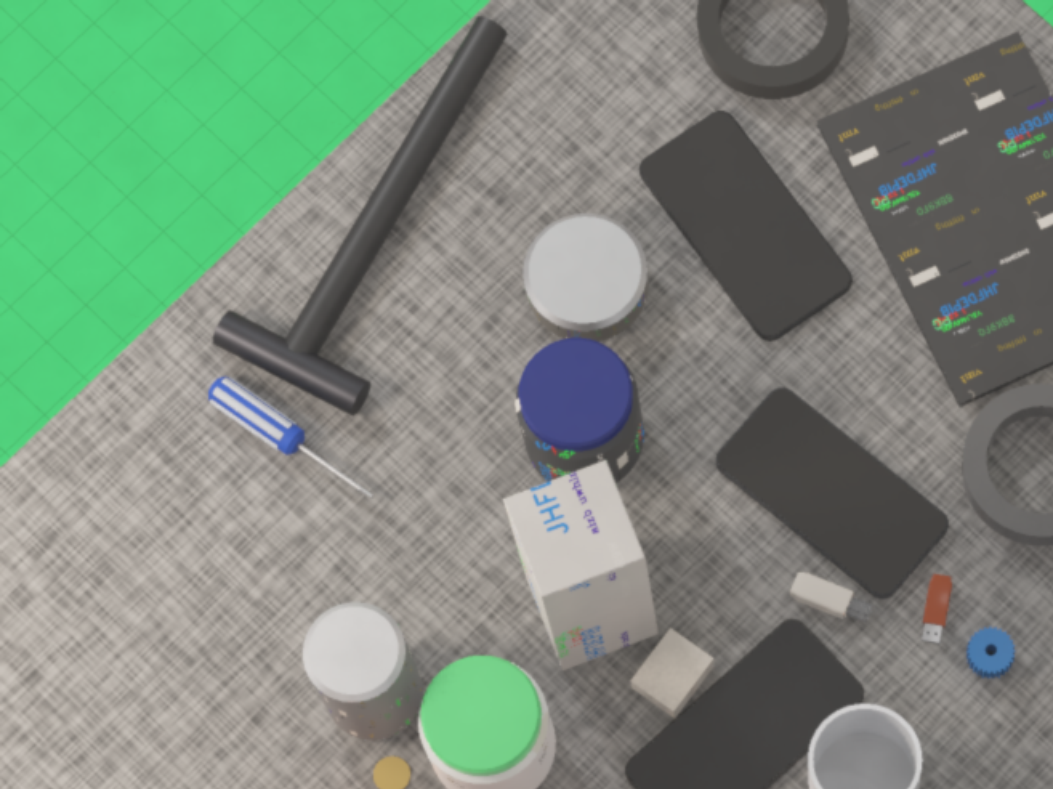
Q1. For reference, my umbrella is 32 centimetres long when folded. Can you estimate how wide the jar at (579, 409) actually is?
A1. Somewhere near 8 centimetres.

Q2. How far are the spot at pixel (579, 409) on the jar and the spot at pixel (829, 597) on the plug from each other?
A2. 21 centimetres or so.

